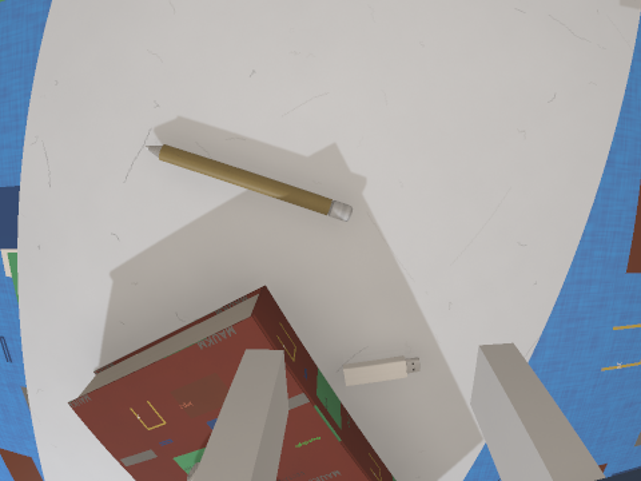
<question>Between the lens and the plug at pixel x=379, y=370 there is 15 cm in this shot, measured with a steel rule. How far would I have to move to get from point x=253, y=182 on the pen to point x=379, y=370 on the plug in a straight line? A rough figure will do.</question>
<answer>8 cm</answer>
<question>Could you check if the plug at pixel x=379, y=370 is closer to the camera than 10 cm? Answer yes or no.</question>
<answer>No</answer>
